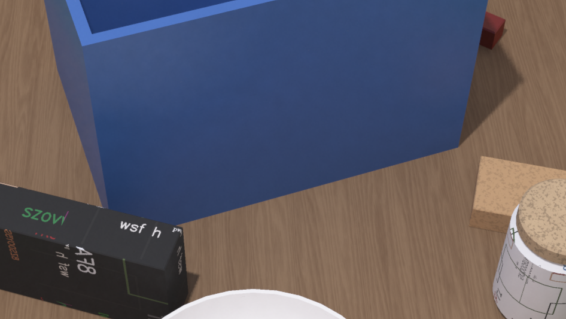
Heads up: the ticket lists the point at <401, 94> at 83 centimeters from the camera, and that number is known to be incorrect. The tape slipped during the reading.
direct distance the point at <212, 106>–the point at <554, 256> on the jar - 26.2 centimeters
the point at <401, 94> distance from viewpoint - 92.1 centimeters
